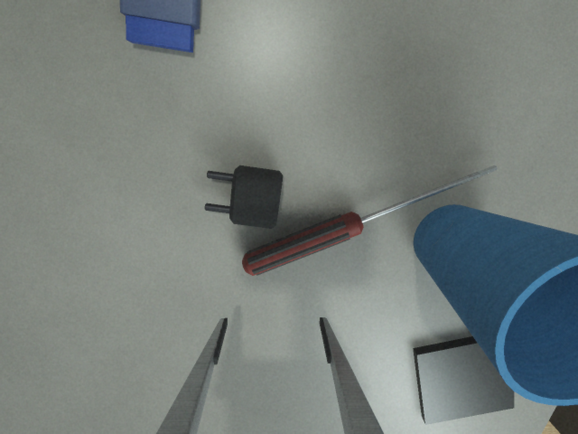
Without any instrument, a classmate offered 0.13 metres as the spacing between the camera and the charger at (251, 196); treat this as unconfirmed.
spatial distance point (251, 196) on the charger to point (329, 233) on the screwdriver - 0.05 metres.
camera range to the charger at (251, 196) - 0.16 metres.
